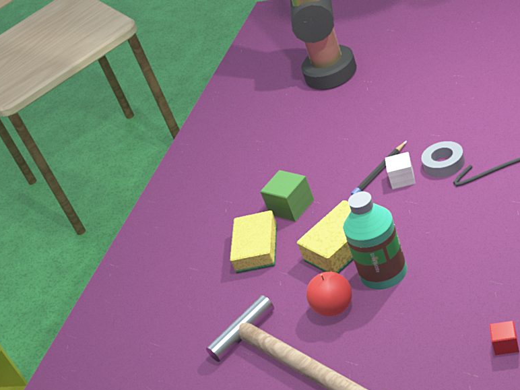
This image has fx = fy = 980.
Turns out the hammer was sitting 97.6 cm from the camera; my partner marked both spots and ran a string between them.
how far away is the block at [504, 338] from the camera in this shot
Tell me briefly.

90.4 cm from the camera.

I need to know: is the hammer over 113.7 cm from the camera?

no

